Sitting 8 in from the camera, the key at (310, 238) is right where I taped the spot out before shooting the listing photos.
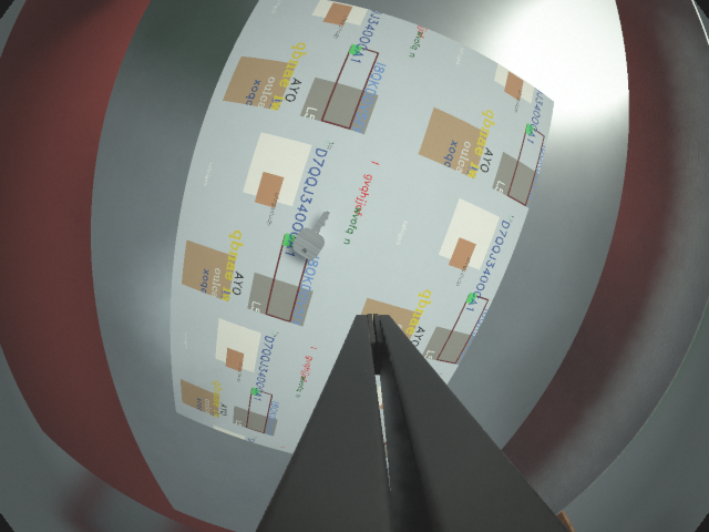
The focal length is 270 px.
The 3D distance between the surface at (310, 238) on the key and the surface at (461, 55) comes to 8 in.
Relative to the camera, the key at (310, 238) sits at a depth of 8 in.
